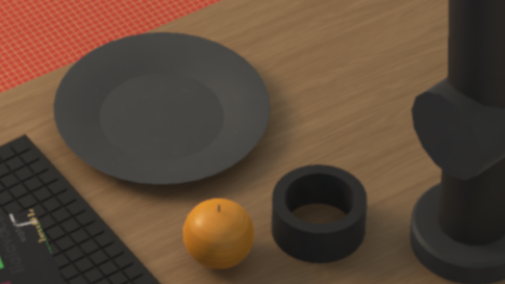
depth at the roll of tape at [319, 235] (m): 3.3
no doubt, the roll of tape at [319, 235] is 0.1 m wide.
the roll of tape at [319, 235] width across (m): 0.1
